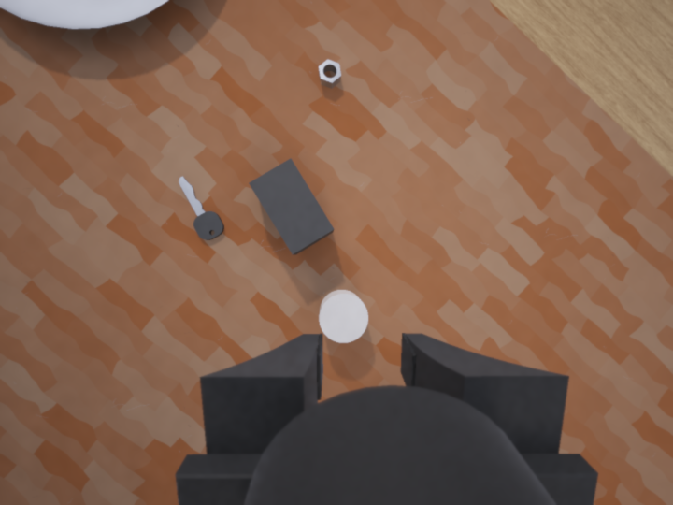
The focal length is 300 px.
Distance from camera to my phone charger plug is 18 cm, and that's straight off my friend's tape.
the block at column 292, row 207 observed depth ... 21 cm
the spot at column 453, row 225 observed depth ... 24 cm
